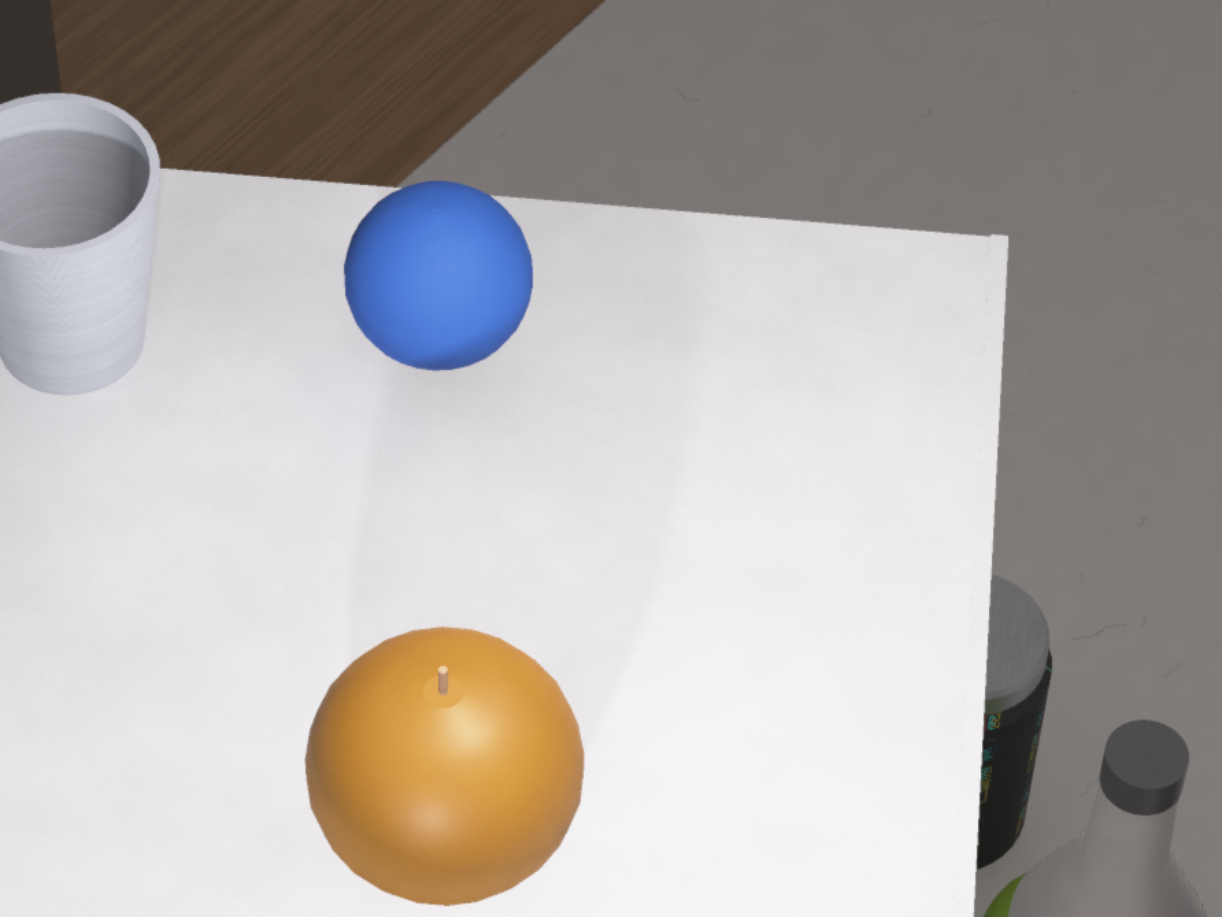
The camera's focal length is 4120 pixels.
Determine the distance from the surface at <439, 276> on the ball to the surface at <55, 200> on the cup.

0.13 meters

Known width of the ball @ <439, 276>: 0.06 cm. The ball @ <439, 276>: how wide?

About 0.06 meters, going by the photo. Is 0.06 cm a typo?

